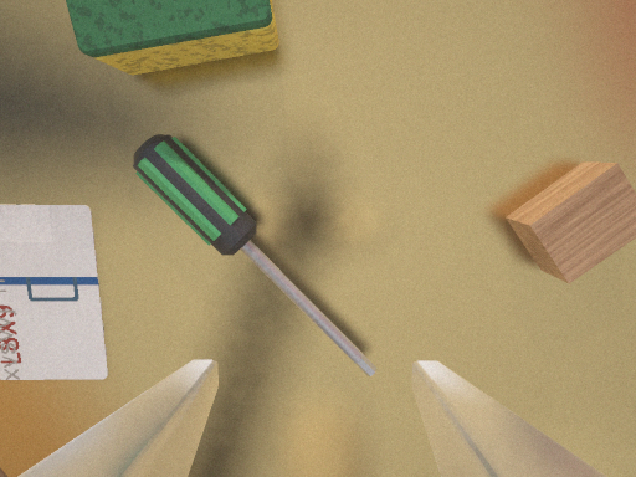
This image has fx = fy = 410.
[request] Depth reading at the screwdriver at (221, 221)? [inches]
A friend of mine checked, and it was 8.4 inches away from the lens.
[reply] 8.4
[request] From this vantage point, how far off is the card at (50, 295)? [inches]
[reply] 9.7
